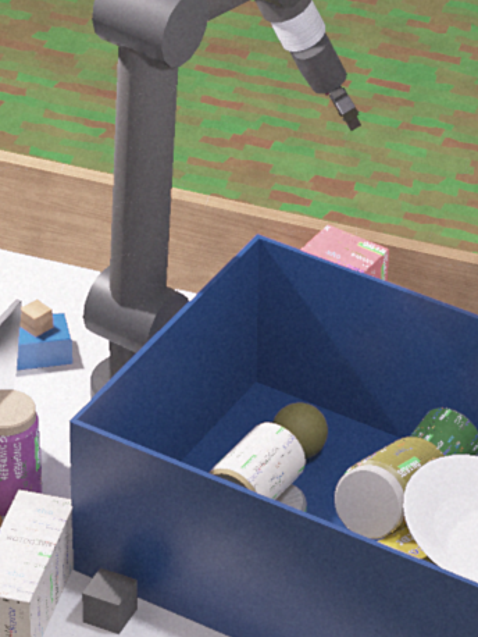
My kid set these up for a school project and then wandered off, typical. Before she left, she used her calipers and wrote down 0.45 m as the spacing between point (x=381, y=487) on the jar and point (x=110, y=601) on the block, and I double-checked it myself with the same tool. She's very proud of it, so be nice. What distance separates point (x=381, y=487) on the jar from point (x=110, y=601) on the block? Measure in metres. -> 0.45
